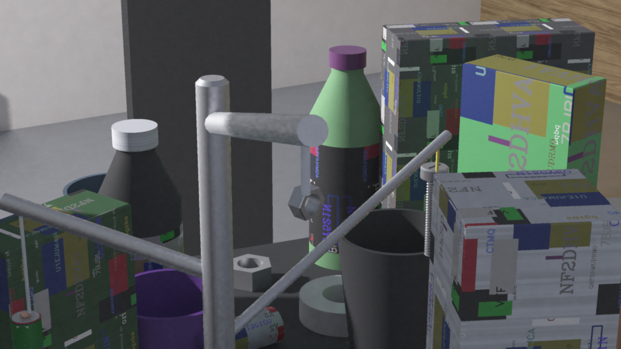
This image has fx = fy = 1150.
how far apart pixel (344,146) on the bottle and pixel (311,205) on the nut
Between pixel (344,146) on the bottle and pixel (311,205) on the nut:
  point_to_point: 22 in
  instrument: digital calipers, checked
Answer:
22 in
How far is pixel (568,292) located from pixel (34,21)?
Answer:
142.9 in
